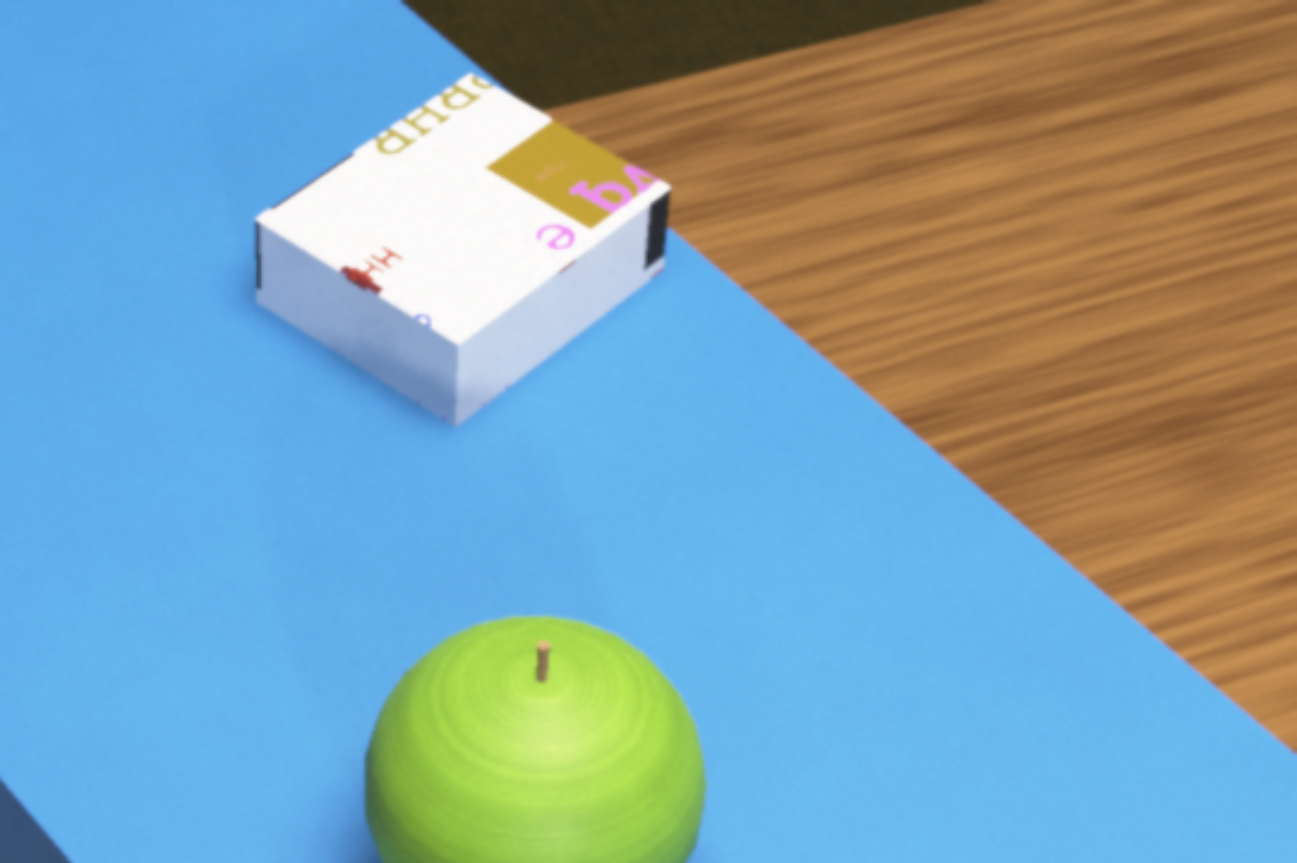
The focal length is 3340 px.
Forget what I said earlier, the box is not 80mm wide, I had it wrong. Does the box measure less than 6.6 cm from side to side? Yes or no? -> no
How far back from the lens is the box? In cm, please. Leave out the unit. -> 83.8
